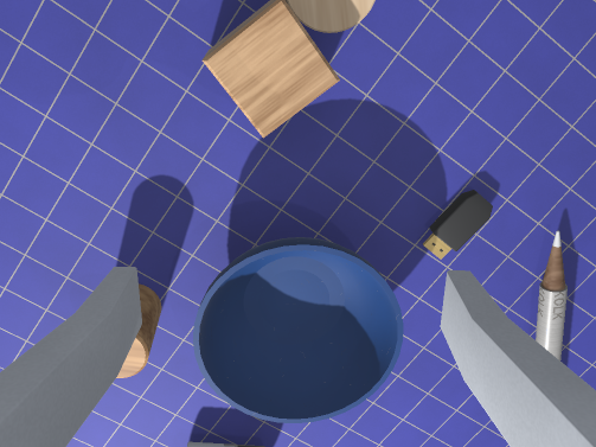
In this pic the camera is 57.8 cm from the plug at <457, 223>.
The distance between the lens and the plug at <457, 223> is 57.8 cm.
